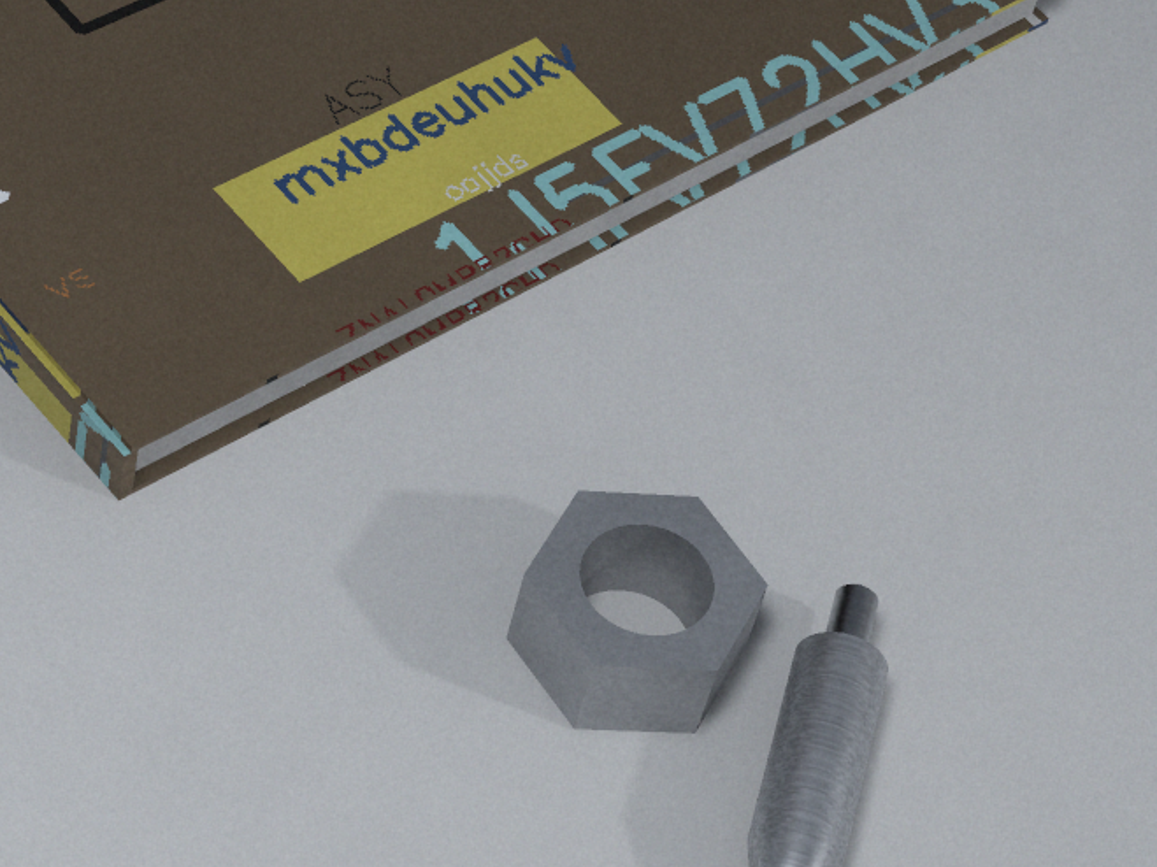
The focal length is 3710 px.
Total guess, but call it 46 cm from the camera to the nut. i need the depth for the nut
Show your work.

Physical size ≈ 2.7 cm
Edges: (537, 555), (731, 668)
Size in the image = sqrt((731 - 537)^2 + (668 - 555)^2) = 225 px
Depth = focal length * physical size / size in the image = 3710 * 2.7 / 225 = 44.5 cm
